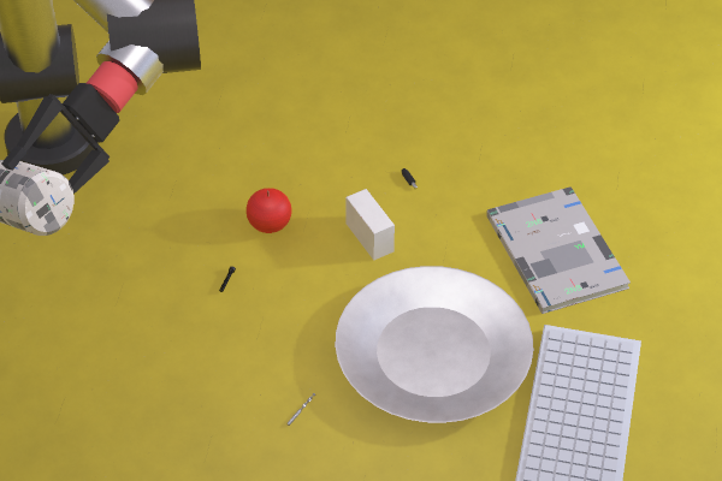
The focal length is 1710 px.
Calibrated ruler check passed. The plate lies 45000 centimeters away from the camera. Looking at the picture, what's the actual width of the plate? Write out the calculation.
45000 centimeters can't be right, so I'll go by the picture.
Depth ≈ 227.1 cm
Opposite edges: (336, 344), (532, 344)
Apparent size = 532 - 336 = 196 px
Physical size = depth * apparent size / focal length = 227.1 * 196 / 1710 = 26.0 cm
